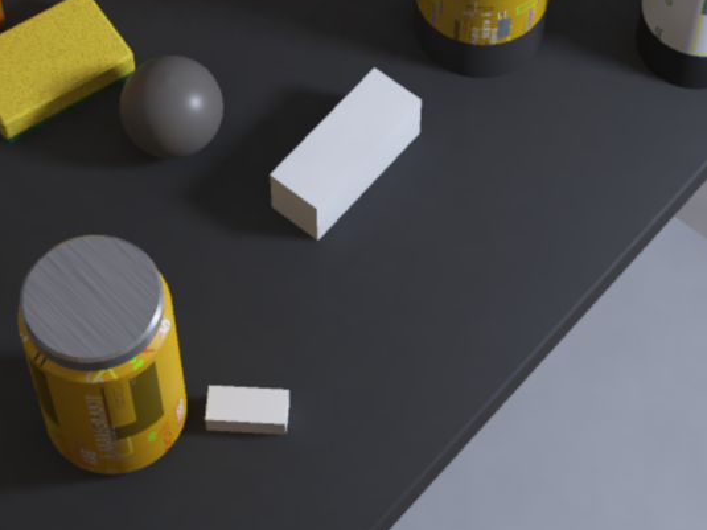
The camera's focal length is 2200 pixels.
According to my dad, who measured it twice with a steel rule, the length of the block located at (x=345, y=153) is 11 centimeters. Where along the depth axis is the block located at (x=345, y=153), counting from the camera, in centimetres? 137.6 centimeters
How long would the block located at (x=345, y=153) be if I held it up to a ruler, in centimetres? 11 centimeters
